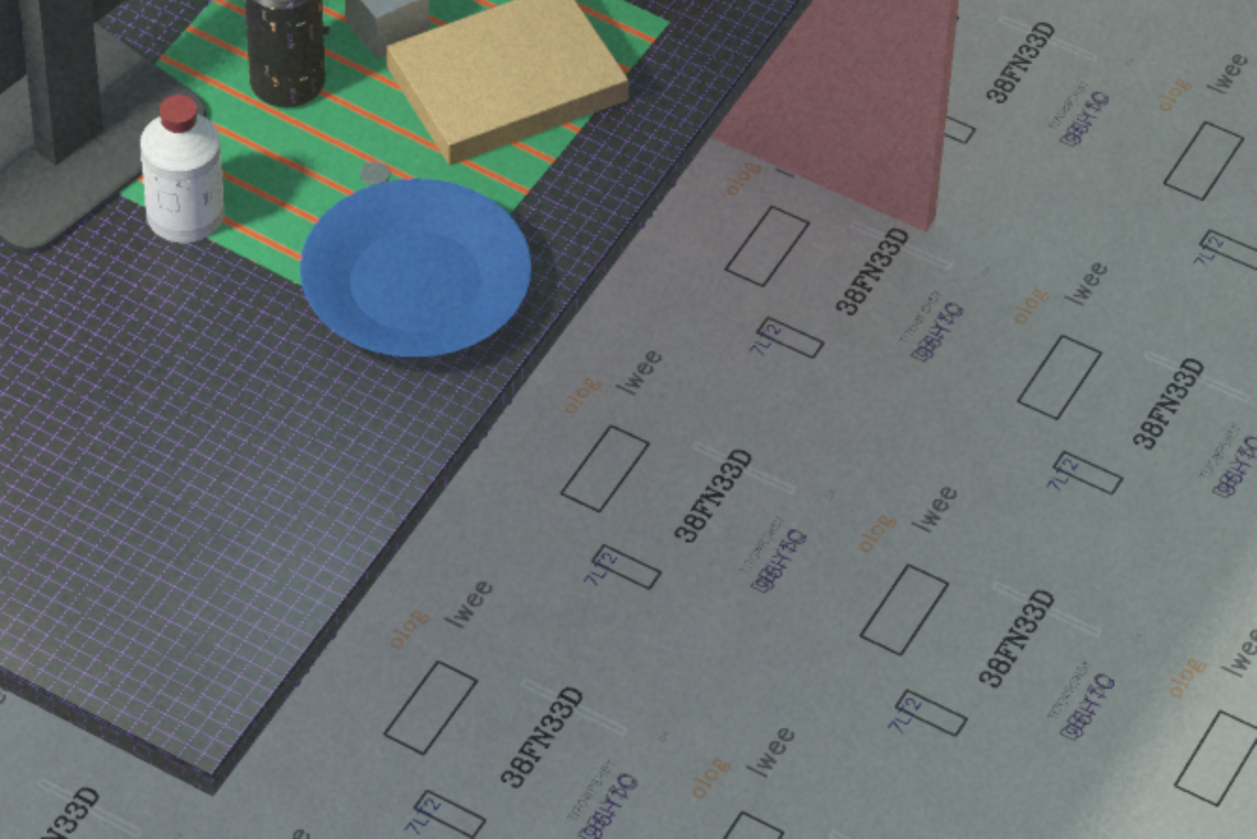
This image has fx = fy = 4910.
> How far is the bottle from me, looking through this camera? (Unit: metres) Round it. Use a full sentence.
The distance between the lens and the bottle is 4 m.
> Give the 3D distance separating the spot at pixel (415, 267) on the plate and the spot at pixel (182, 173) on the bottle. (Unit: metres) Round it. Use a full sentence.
The vector from the spot at pixel (415, 267) on the plate to the spot at pixel (182, 173) on the bottle has a length of 0.2 m.
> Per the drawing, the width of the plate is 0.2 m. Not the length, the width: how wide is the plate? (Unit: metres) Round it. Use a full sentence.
The width of the plate is 0.2 m.
